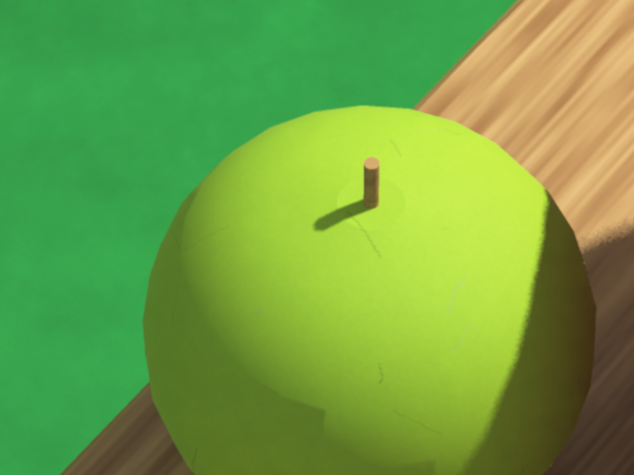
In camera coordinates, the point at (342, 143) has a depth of 50cm.
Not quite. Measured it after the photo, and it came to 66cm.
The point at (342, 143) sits 66cm from the camera.
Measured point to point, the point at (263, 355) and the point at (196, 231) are 4cm apart.
